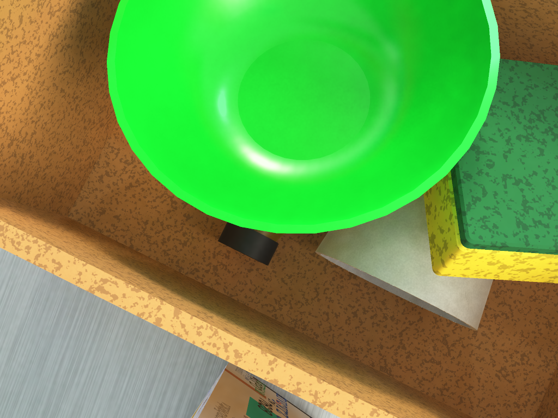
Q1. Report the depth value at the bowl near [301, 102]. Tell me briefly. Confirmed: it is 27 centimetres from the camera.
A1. It's 27 centimetres away.

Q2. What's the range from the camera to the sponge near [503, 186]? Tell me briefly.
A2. The camera is 23.3 centimetres from the sponge near [503, 186].

